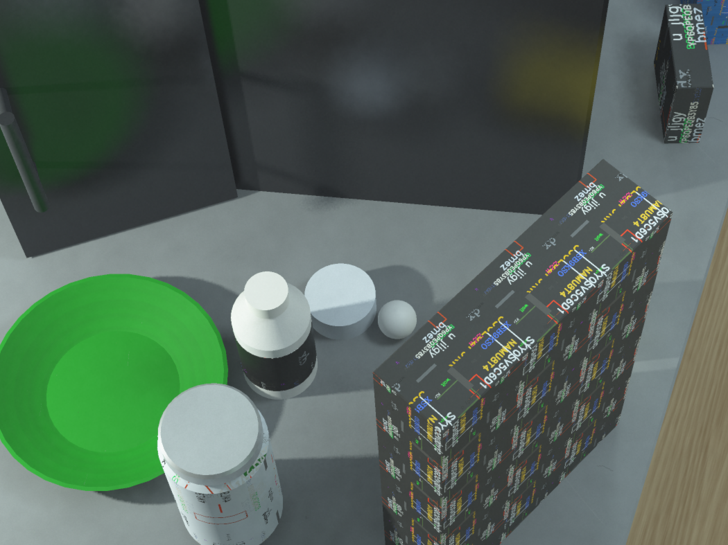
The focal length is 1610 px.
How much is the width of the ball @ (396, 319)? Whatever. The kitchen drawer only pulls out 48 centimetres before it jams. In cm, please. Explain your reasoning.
Depth ≈ 118.7 cm
Edge pixels: (378, 319), (416, 319)
Span in pixels = 416 - 378 = 38 px
True span = depth × span in pixels / focal length = 118.7 × 38 / 1610 = 2.8 cm
